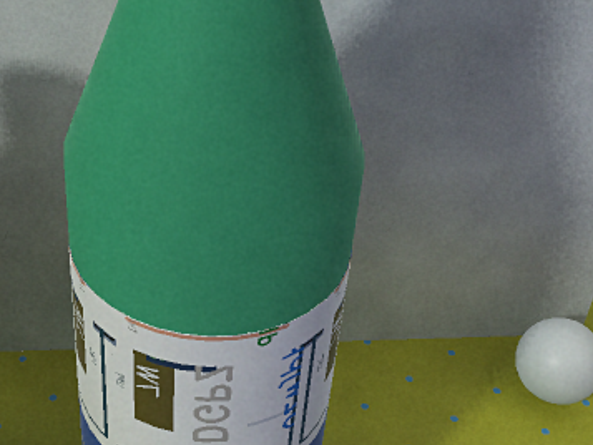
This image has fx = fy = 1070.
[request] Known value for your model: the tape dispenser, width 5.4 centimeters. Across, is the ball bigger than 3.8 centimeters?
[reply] no
